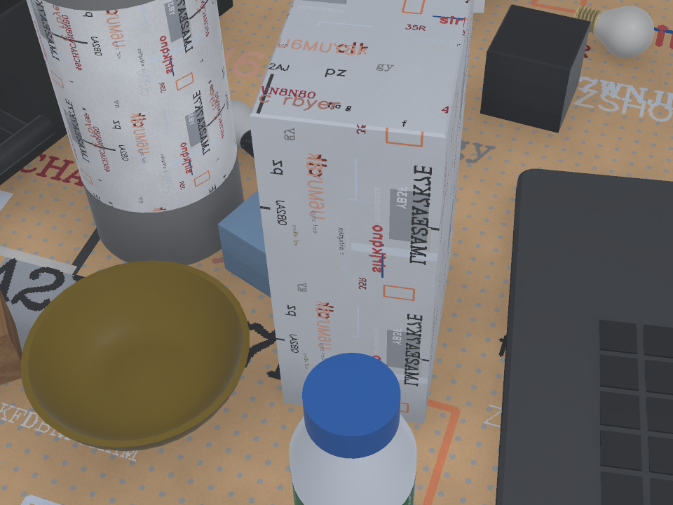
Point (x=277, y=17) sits 62 centimetres from the camera.
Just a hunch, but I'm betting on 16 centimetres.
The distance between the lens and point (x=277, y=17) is 62 centimetres.
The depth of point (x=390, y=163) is 31 centimetres.
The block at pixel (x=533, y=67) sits 52 centimetres from the camera.
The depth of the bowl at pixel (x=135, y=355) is 45 centimetres.
